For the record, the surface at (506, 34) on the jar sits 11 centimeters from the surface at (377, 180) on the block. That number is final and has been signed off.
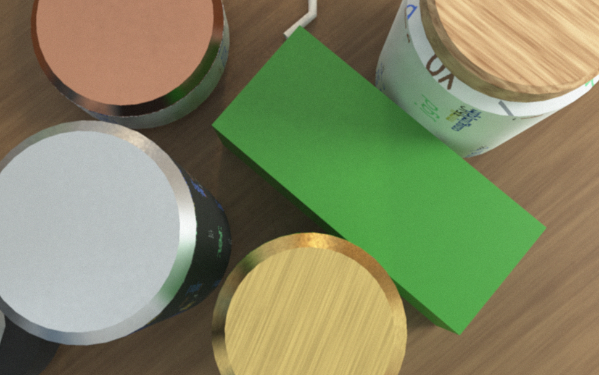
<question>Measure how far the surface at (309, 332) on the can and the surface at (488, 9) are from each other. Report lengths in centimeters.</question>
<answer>14.6 centimeters</answer>
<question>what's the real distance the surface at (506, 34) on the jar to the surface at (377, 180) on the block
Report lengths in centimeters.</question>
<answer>11 centimeters</answer>
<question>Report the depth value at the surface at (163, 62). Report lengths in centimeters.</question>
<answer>37.1 centimeters</answer>
